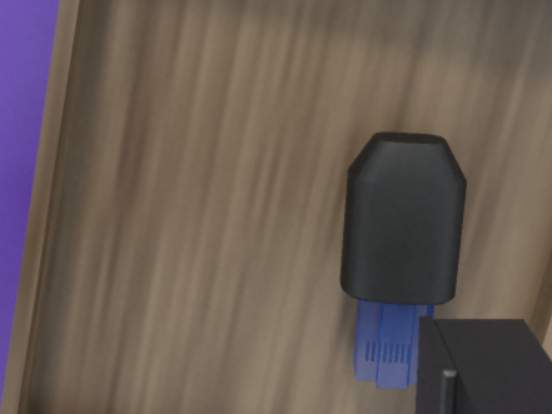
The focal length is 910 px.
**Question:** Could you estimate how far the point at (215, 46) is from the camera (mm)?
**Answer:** 145

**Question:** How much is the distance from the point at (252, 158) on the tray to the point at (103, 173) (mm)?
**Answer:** 25

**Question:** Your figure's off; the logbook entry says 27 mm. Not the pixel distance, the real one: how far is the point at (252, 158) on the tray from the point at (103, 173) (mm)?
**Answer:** 27

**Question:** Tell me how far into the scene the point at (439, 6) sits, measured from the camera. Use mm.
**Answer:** 153

